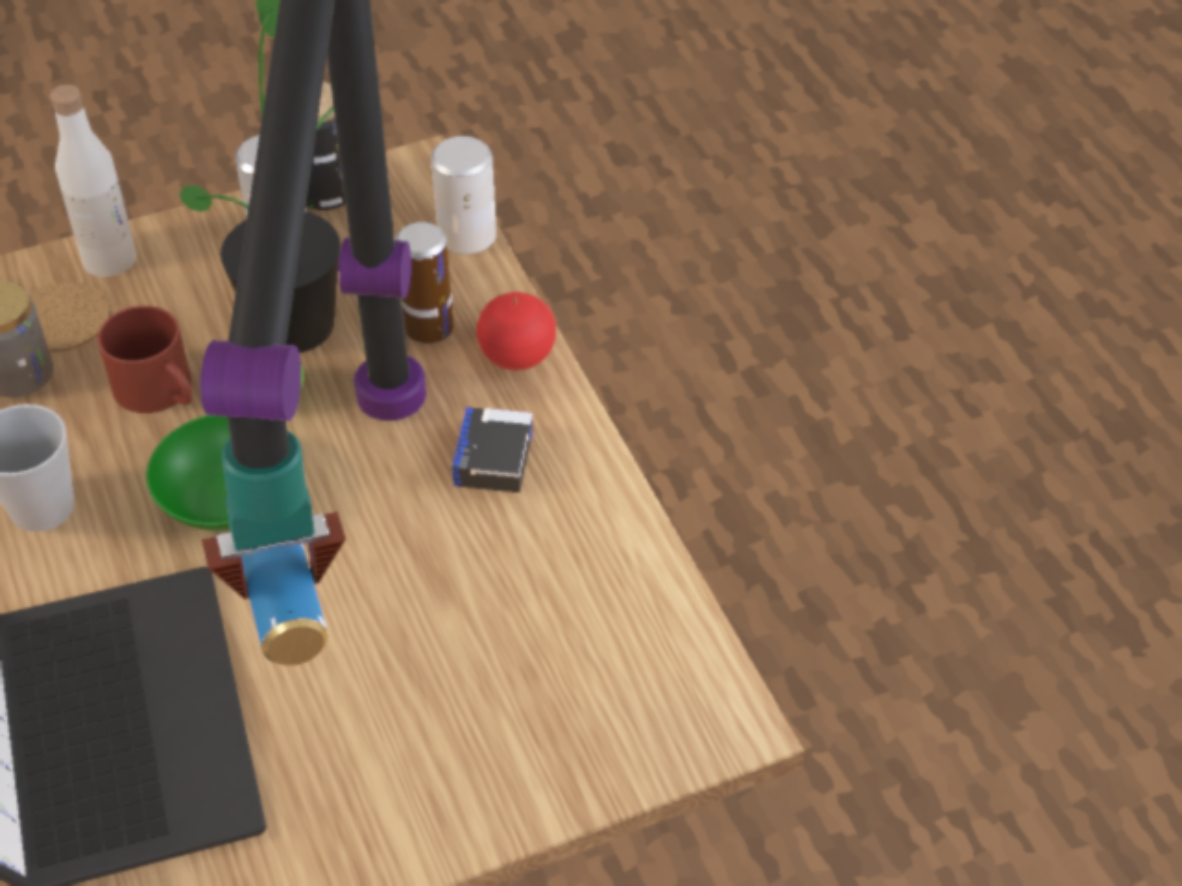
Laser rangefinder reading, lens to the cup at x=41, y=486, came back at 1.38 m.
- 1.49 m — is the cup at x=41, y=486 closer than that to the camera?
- Yes
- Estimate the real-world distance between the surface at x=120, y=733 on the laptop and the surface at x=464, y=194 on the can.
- Straight line: 0.54 m.
